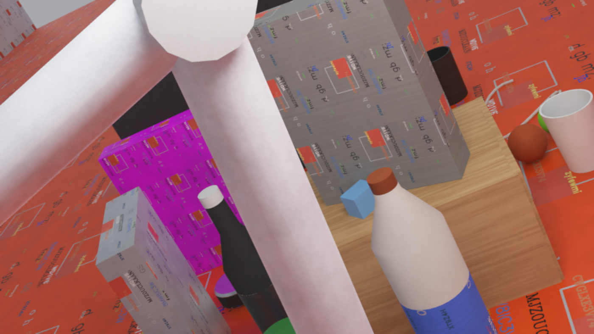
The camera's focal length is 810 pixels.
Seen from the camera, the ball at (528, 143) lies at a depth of 132 centimetres.
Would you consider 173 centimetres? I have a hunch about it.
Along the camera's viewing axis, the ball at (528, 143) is 132 centimetres out.
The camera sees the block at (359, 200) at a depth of 107 centimetres.
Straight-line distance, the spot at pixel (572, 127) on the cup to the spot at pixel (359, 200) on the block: 37 centimetres.
